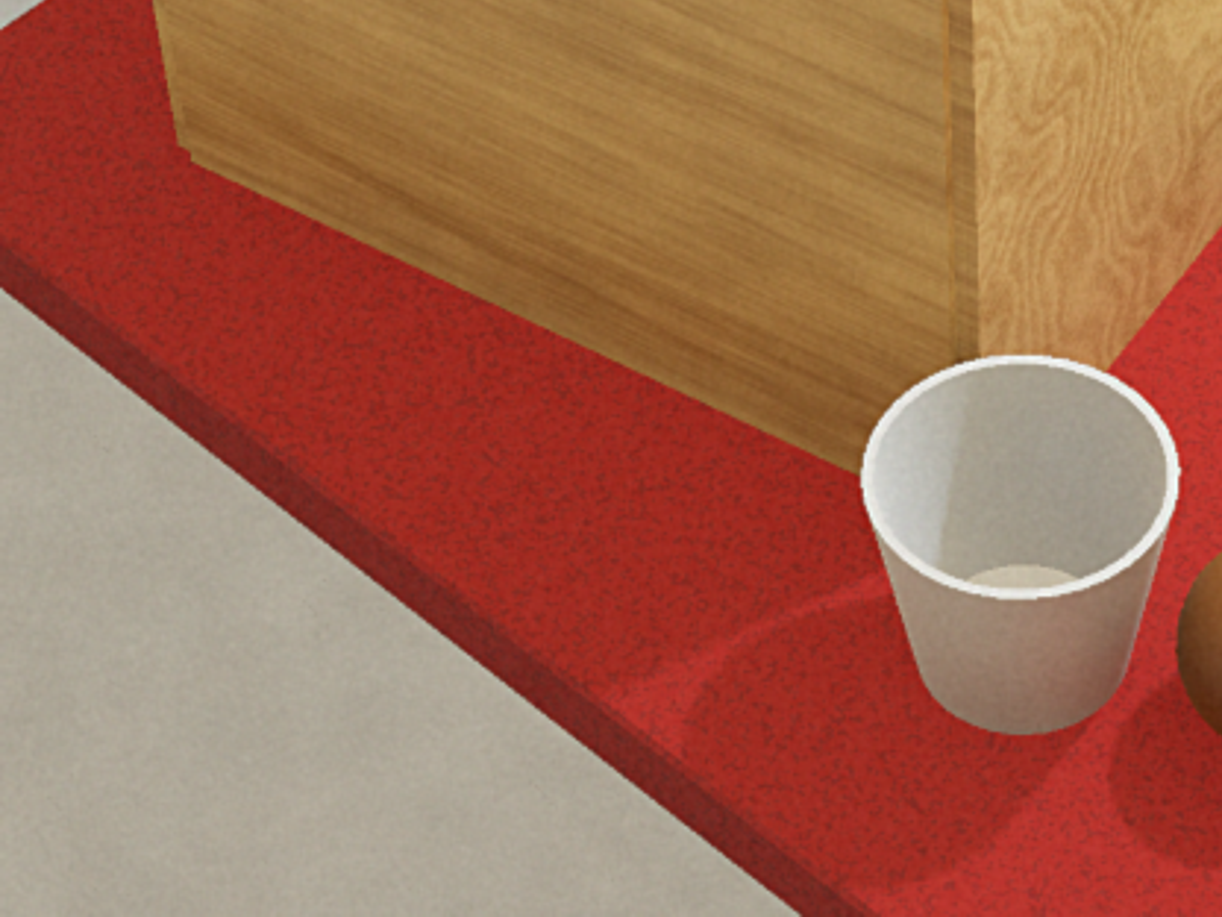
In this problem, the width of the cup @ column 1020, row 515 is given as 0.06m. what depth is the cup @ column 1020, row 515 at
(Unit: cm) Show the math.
True size = 6.0 cm (given)
Endpoints: (865, 498), (1150, 580)
Size in pixels = sqrt((1150 - 865)**2 + (580 - 498)**2) = 297 px
Focal length ~ 5500 px
Distance from the camera = focal length * true size / size in pixels = 5500 * 6.0 / 297 = 111.1 cm
